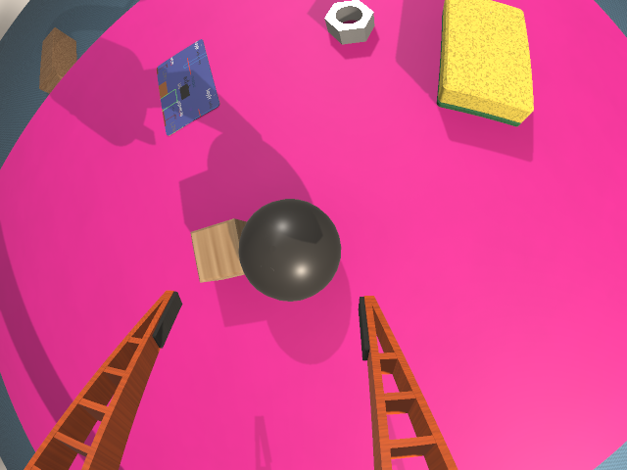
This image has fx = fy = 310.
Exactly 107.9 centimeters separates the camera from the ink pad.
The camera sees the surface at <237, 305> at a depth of 20.5 centimeters.
